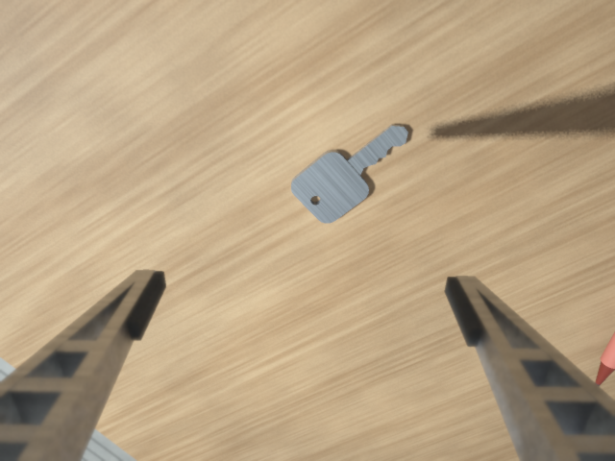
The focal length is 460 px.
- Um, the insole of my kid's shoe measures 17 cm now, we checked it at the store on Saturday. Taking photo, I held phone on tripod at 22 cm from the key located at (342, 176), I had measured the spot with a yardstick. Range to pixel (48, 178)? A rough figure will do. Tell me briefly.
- The distance from the camera to pixel (48, 178) is 22 cm.
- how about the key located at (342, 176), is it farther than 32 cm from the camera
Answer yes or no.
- No
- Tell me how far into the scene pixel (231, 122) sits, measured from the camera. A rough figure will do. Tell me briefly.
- Pixel (231, 122) is at a depth of 21 cm.
